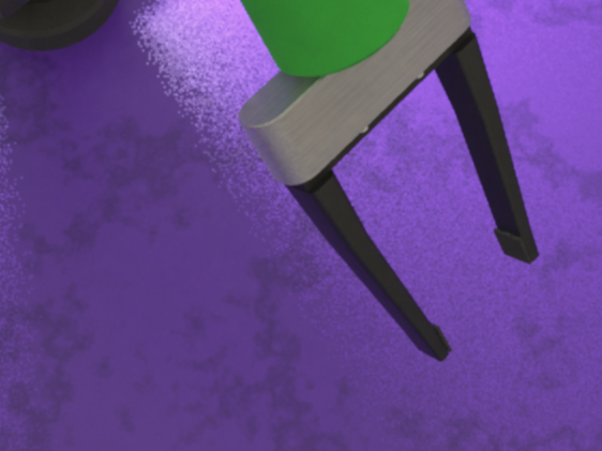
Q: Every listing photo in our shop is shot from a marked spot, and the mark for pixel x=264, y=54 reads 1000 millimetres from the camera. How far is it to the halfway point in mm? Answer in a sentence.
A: It works out to 500 millimetres.
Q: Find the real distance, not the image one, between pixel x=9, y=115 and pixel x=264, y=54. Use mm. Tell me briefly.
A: Straight line: 240 millimetres.
